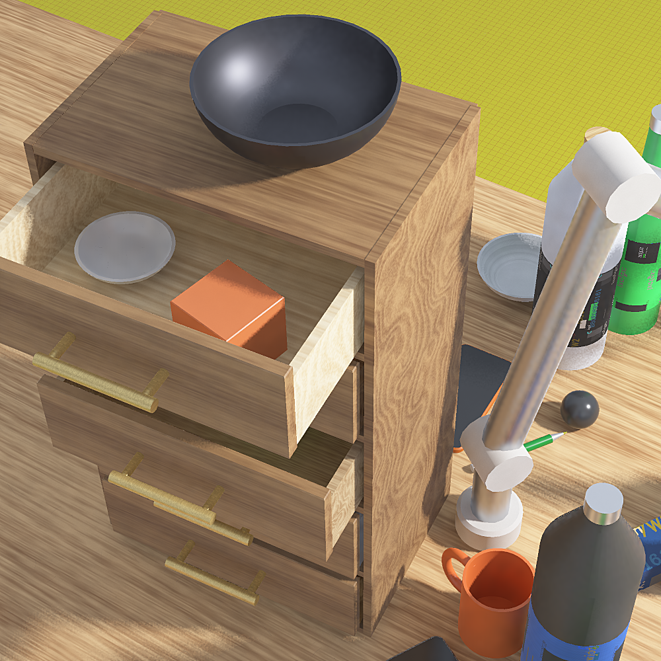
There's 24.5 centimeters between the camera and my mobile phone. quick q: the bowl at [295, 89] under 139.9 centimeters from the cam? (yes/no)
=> Yes
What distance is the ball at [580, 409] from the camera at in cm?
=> 153.3
